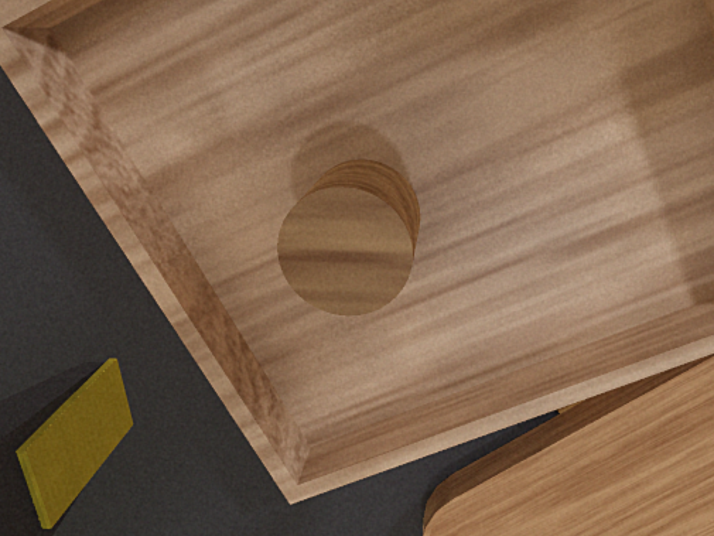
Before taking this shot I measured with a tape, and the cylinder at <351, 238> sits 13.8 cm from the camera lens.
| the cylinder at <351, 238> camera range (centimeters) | 13.8 |
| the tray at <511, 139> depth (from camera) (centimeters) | 15.6 |
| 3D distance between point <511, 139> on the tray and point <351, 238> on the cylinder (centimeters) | 5 |
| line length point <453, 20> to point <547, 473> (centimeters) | 13 |
